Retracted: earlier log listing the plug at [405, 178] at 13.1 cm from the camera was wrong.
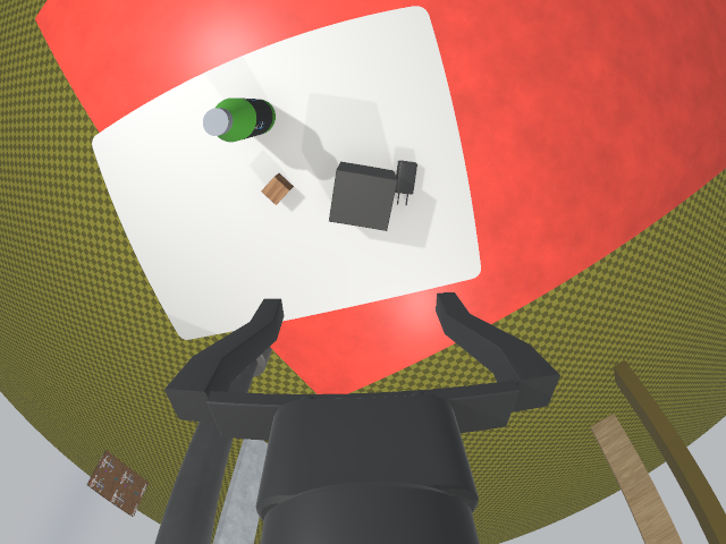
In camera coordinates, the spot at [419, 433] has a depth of 8.5 cm.
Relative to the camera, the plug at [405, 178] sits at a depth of 47.1 cm.
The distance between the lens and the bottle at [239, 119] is 33.8 cm.
